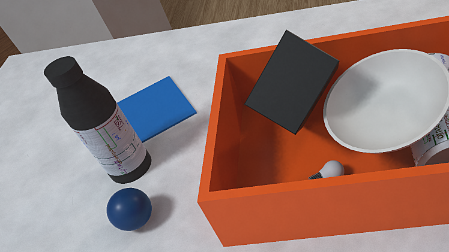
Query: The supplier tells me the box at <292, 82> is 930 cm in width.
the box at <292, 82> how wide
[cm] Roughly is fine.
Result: 930 cm can't be right. It looks like about 5 cm.
